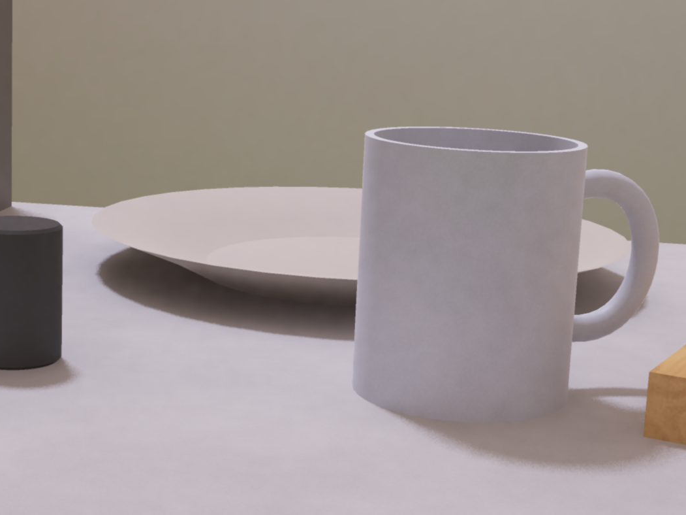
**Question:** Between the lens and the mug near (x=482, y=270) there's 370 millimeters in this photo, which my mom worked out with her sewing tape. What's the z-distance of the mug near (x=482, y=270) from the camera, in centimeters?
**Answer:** 37 cm

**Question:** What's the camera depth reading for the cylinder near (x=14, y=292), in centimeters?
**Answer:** 40 cm

